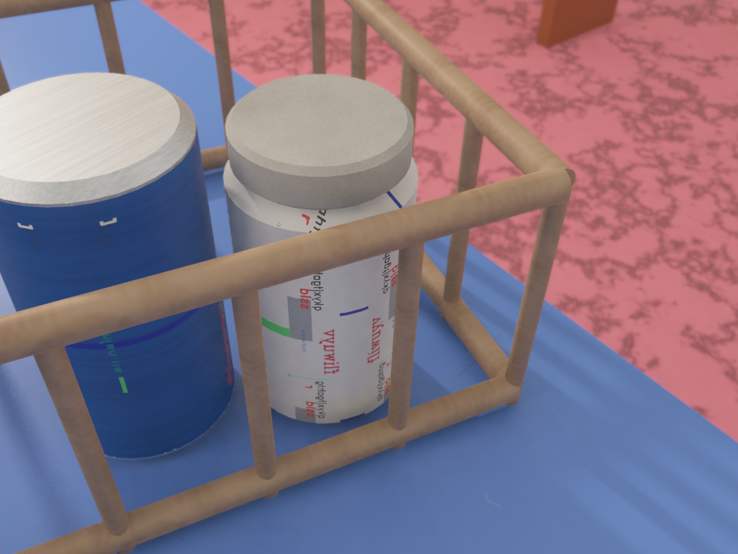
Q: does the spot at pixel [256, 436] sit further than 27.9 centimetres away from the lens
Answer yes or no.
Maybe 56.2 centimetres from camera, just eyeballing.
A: no
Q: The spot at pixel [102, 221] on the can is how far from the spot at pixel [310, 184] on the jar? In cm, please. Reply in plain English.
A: 5.6 centimetres
